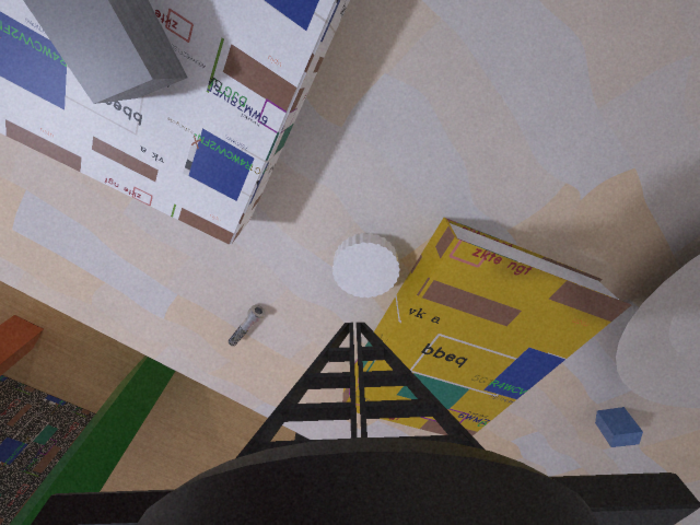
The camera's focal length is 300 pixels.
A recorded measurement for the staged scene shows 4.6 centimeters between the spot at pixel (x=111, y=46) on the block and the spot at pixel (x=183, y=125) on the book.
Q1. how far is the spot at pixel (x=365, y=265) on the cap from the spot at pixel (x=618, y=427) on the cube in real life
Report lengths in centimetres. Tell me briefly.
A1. I get 37 centimetres.

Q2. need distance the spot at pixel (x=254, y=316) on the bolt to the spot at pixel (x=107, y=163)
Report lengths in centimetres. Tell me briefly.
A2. 16.1 centimetres

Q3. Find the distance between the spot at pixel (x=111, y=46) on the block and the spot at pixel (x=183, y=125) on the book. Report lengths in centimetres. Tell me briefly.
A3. 4.6 centimetres

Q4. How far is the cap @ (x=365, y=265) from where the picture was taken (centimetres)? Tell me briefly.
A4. That's 24.4 centimetres.

